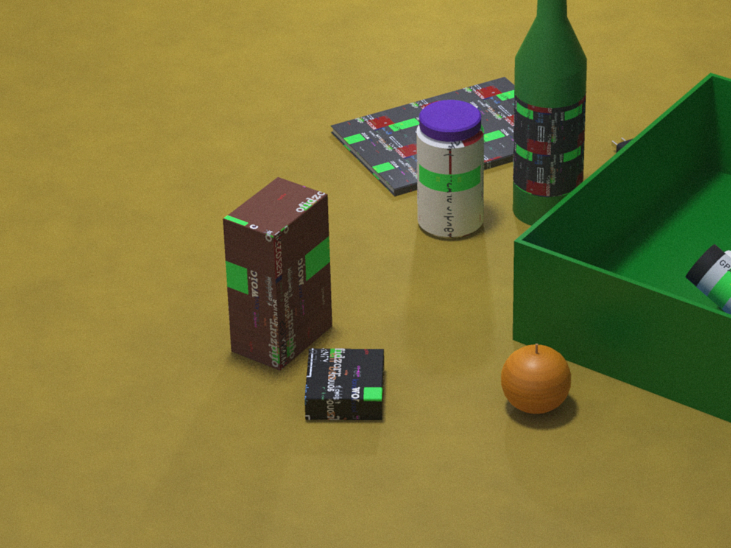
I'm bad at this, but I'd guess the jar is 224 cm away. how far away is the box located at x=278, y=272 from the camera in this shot About 244 cm.
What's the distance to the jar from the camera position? About 263 cm.
